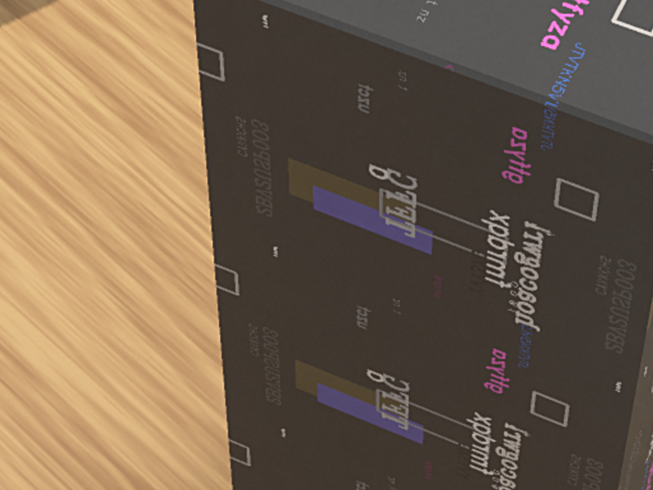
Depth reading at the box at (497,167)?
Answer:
34 cm.
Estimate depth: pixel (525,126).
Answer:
33 cm.
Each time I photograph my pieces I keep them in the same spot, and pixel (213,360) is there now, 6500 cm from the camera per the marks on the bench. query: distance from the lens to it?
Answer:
About 54 cm, going by the photo. Is 6500 cm a typo?
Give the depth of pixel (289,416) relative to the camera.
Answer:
42.5 cm.
